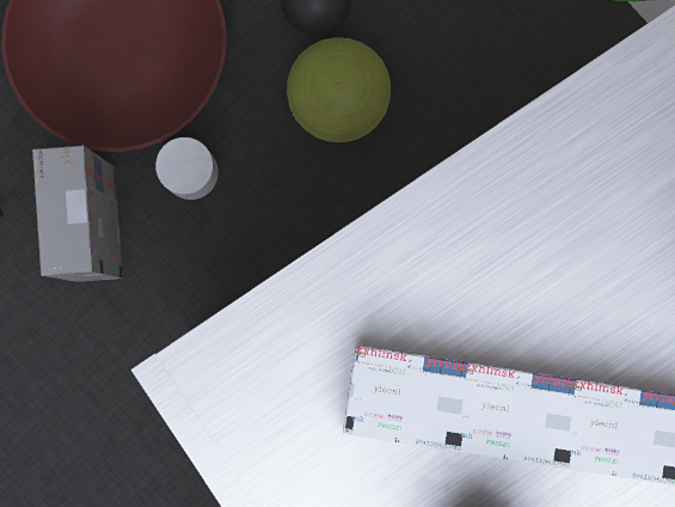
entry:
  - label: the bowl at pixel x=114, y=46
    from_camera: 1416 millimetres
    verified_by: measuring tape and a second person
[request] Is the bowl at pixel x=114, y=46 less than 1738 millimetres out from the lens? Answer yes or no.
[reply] yes
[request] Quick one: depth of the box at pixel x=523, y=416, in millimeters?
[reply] 928 millimetres
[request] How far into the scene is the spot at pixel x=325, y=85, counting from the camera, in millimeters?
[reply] 1339 millimetres
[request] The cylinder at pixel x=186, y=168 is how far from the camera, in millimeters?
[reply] 1357 millimetres
